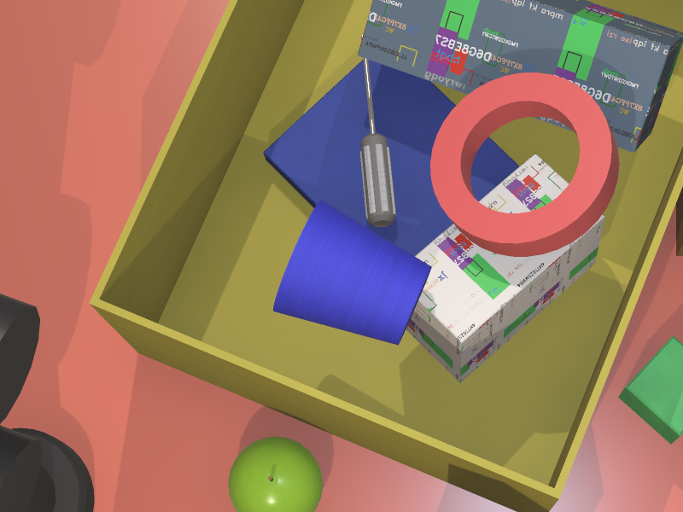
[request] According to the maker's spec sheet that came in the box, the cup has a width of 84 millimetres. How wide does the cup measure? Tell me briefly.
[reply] That's given as 84 millimetres.
